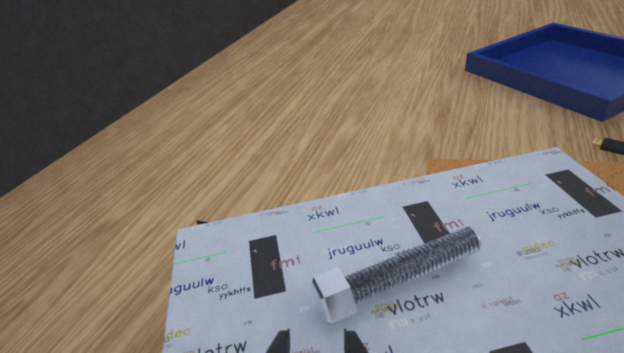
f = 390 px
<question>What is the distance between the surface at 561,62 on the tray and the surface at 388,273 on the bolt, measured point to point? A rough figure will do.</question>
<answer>45 centimetres.</answer>
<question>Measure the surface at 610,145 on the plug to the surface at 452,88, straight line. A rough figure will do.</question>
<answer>17 centimetres.</answer>
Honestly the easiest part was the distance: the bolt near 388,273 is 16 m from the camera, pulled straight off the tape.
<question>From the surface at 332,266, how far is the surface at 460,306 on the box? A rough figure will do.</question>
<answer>6 centimetres.</answer>
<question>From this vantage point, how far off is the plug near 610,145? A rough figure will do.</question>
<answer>33 centimetres.</answer>
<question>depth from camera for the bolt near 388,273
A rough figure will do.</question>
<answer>That 16 m doesn't fit this picture. I'd estimate 16 centimetres.</answer>
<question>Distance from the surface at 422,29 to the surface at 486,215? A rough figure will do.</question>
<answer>51 centimetres.</answer>
